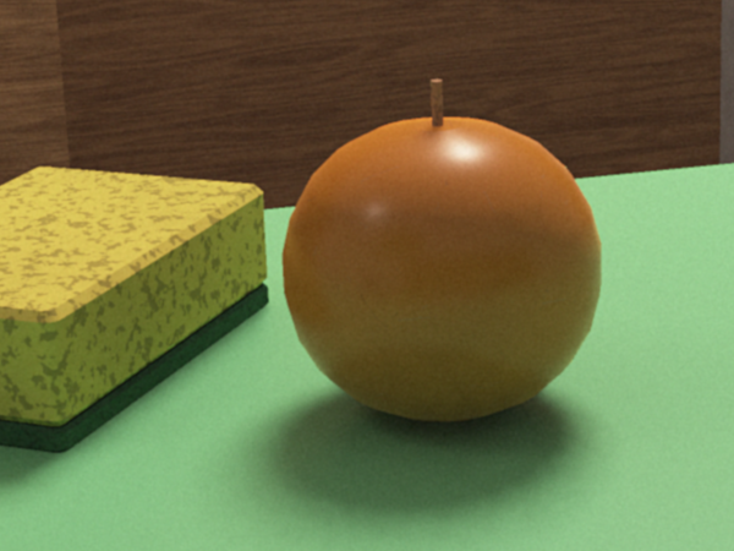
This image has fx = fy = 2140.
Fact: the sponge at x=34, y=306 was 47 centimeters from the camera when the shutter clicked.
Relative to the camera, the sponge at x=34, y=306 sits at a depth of 47 centimeters.
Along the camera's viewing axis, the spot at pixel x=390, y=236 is 45.1 centimeters out.
